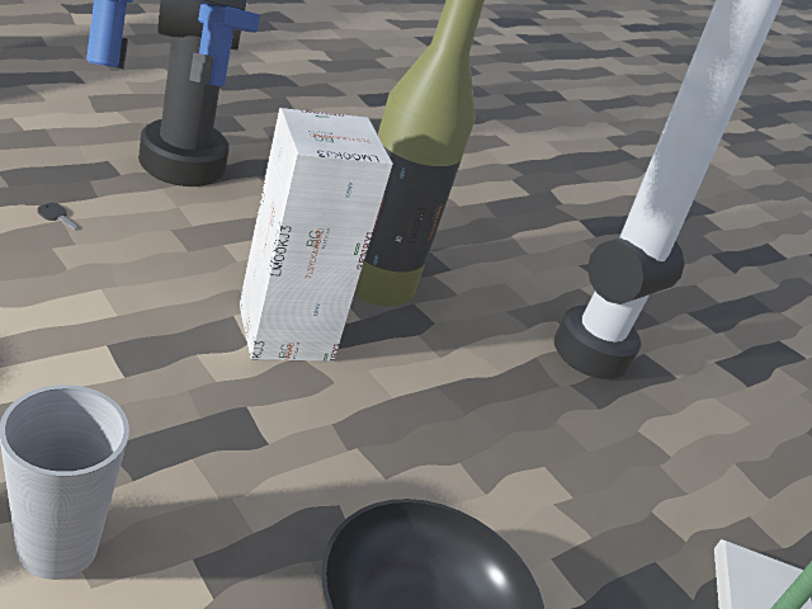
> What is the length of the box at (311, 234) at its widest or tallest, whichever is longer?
0.203 metres
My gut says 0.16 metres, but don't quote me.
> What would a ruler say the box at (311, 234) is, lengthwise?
0.203 metres
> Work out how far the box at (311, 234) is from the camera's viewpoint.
0.668 metres
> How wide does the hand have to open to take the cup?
0.061 metres
